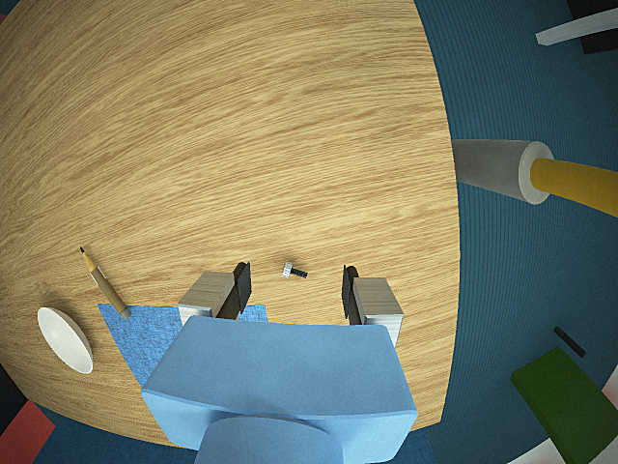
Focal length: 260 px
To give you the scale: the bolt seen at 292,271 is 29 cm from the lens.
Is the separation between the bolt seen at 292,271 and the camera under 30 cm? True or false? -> True.
